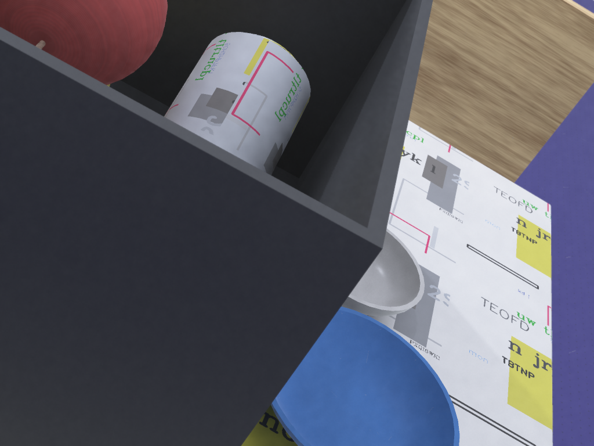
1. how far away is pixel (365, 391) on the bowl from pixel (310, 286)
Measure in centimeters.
21.2 centimeters
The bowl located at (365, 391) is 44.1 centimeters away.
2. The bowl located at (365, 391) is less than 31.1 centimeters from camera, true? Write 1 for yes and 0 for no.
0
